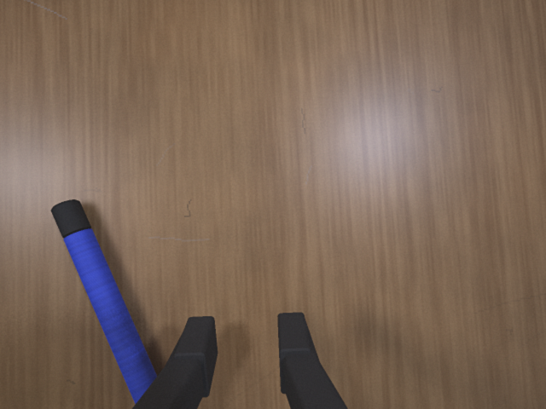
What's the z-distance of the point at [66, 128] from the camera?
0.157 m
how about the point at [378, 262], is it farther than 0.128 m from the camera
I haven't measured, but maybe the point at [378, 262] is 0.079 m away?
yep
